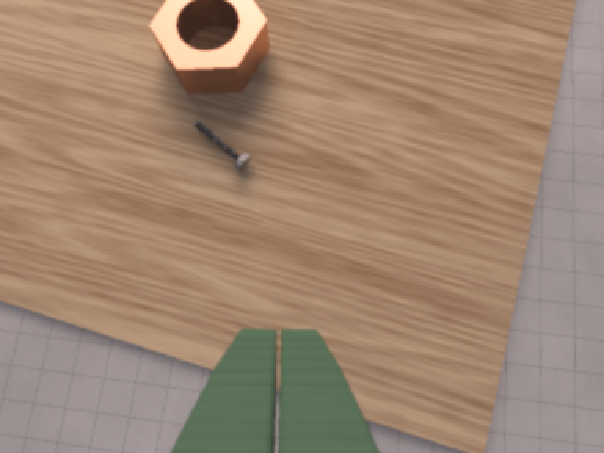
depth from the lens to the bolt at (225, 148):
23 cm.
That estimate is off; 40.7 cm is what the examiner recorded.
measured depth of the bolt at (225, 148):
40.7 cm.
